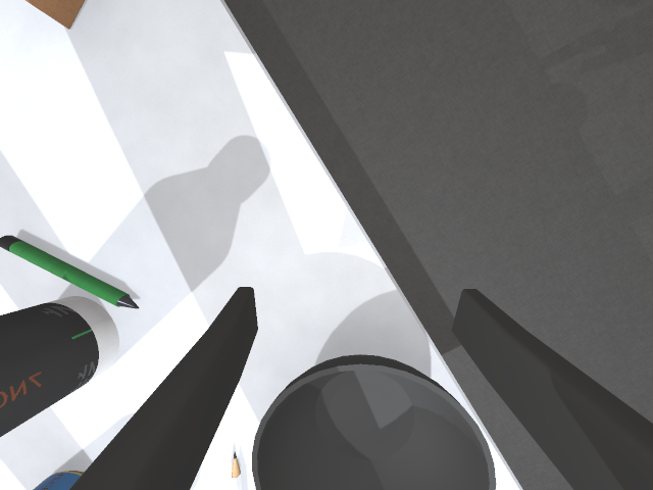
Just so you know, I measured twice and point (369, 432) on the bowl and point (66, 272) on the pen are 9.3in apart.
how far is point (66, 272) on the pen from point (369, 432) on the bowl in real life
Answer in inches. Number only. 9.3
